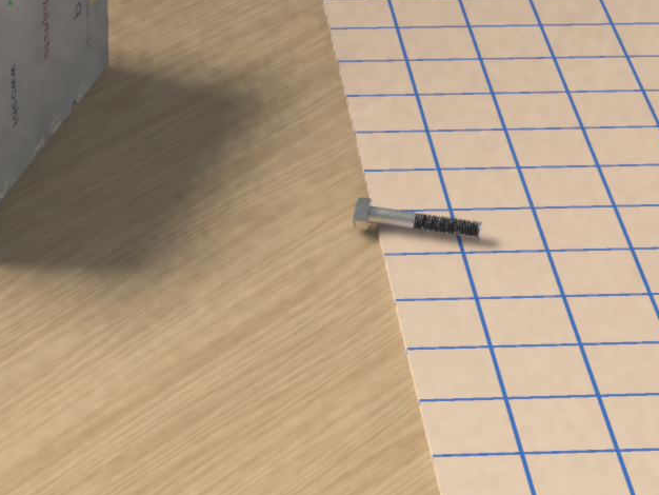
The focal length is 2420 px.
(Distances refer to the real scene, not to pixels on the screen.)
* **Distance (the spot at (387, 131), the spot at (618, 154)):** 8 cm
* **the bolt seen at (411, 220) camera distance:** 83 cm
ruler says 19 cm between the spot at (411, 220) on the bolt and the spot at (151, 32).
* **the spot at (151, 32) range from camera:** 99 cm
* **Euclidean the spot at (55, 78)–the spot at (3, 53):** 6 cm
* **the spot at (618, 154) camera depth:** 91 cm
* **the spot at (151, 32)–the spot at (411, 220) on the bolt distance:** 19 cm
